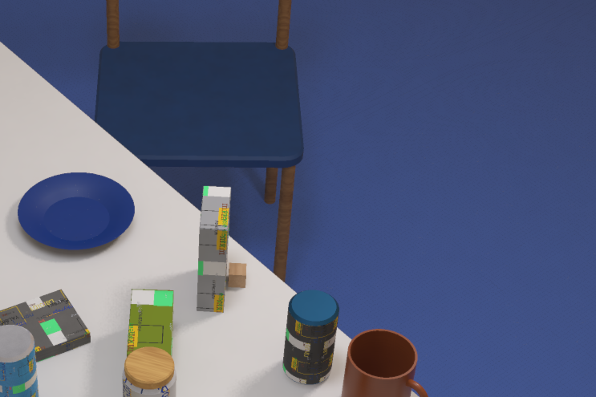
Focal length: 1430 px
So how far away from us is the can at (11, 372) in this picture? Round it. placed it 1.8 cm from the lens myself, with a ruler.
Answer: That 1.8 cm doesn't fit this picture. I'd estimate 1.8m.
